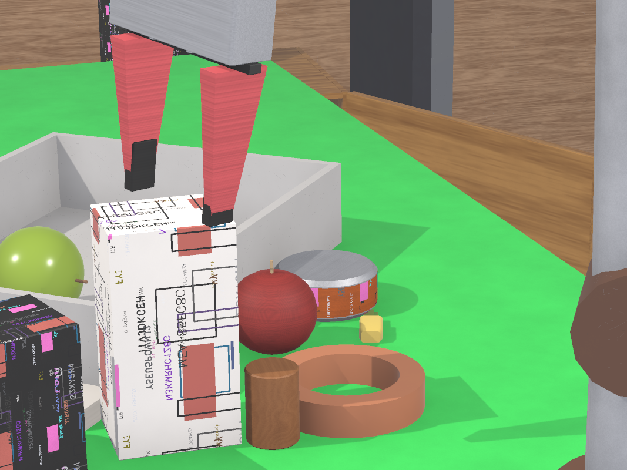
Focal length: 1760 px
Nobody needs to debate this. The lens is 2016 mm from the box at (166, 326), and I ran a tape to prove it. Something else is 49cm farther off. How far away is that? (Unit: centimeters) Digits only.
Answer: 250.6
